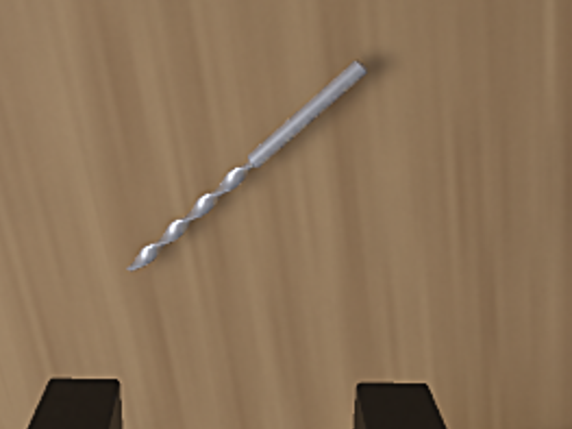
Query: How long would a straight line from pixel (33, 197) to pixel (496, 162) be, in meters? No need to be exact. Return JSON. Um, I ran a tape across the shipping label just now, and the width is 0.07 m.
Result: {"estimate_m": 0.09}
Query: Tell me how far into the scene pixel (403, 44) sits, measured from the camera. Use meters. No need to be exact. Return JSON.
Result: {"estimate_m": 0.13}
